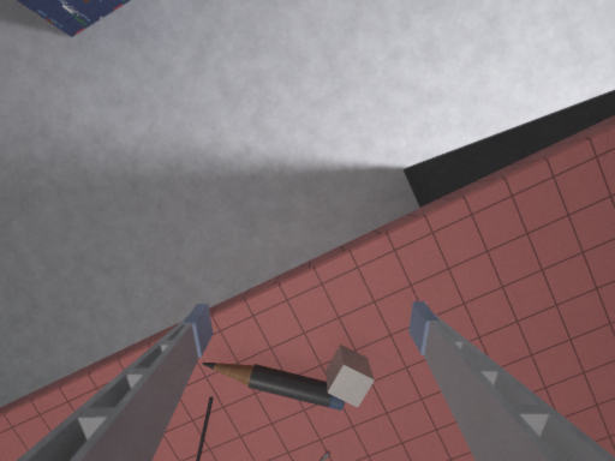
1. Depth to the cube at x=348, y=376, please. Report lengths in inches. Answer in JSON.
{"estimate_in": 6.7}
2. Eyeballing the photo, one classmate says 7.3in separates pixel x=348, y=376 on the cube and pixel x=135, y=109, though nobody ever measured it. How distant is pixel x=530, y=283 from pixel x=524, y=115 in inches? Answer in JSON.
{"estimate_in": 36}
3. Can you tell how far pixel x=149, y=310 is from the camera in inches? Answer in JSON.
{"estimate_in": 36.5}
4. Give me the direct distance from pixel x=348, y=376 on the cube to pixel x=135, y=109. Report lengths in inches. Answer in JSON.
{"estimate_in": 41.3}
